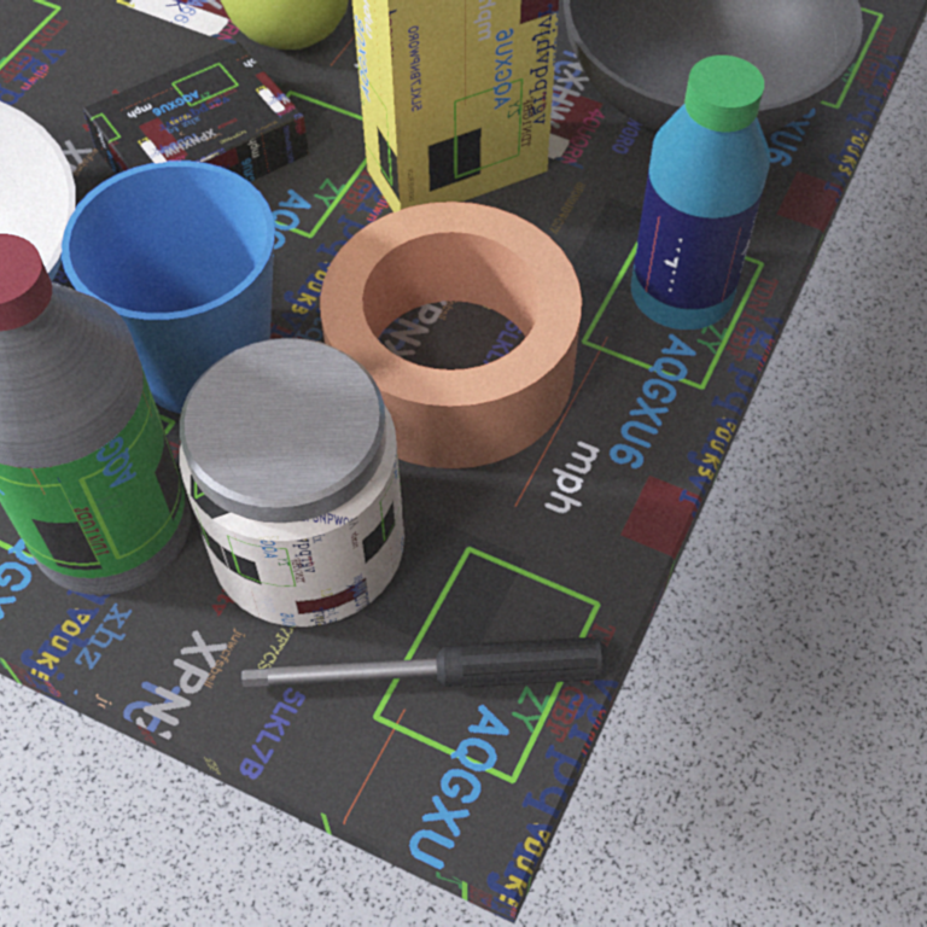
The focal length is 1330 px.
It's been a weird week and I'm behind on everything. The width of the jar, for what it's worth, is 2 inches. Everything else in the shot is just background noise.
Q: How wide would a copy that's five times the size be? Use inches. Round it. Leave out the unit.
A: 10
